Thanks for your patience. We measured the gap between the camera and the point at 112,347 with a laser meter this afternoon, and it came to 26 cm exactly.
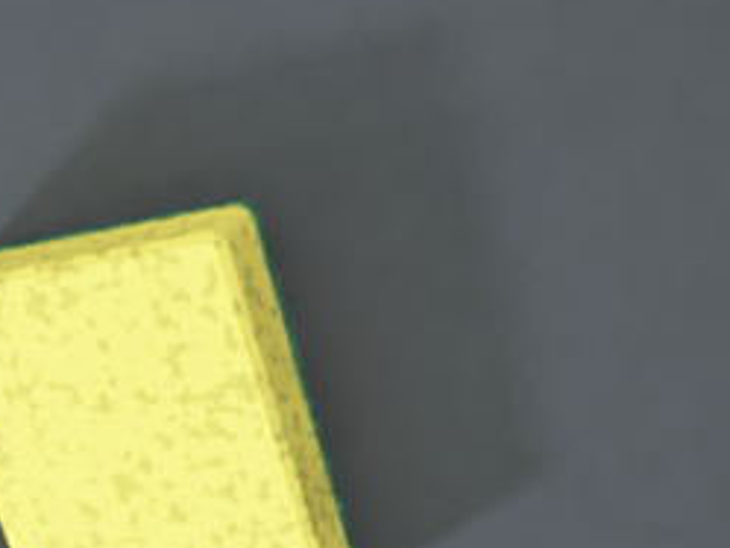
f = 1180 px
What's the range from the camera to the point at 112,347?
26 cm.
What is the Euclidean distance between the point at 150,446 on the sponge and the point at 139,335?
About 2.6 cm.
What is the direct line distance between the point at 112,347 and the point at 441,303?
About 7.5 cm.
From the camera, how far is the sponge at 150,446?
About 26.6 cm.
